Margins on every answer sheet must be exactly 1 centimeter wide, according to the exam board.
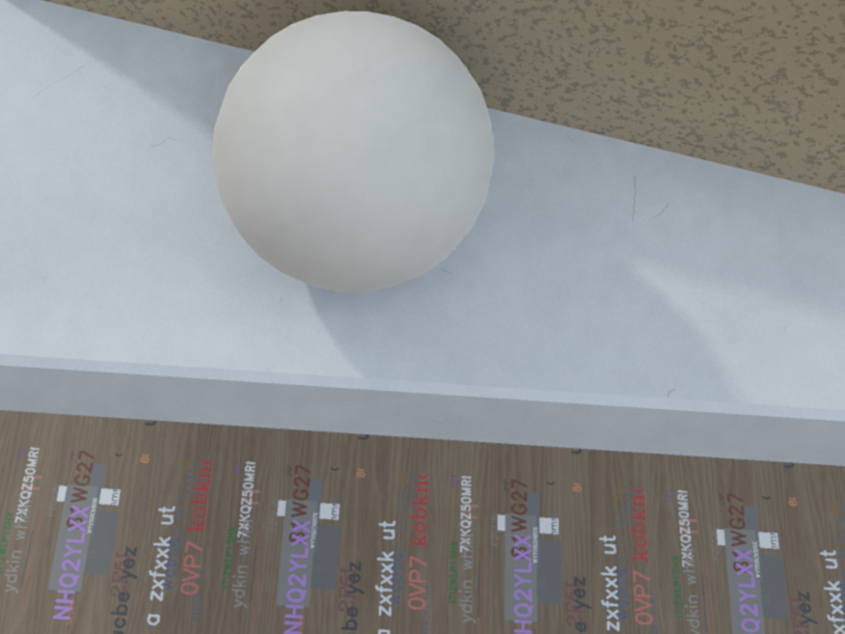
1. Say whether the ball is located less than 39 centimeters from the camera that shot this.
Yes
